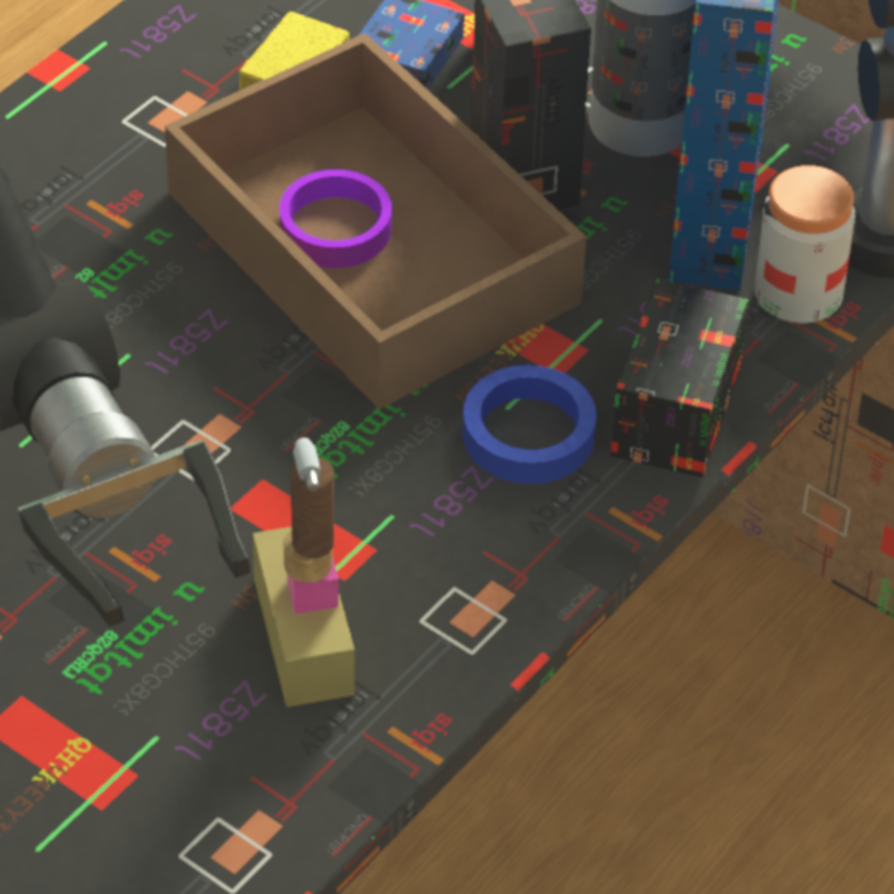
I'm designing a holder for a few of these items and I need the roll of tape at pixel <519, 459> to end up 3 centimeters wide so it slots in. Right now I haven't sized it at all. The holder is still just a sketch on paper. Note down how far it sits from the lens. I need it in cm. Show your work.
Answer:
Actual size ≈ 10.0 cm
Opposite edges: (464, 424), (595, 424)
Size in pixels = 595 - 464 = 131 px
Focal length ≈ 3250 px
Distance from the camera = focal length × actual size / size in pixels = 3250 × 10.0 / 131 = 248.1 cm
